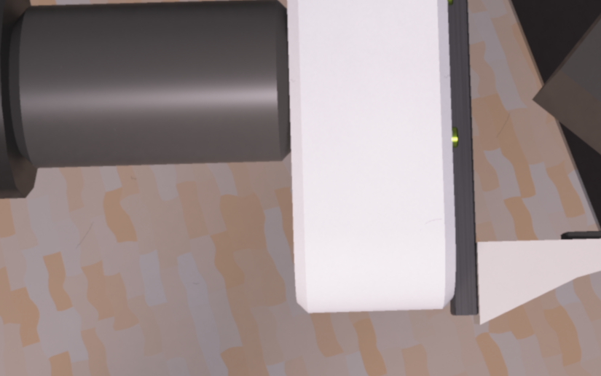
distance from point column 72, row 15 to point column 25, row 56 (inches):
0.6
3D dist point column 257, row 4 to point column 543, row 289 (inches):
3.8
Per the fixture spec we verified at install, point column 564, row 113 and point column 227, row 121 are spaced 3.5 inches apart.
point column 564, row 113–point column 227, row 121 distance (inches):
3.5
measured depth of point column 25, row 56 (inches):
15.5
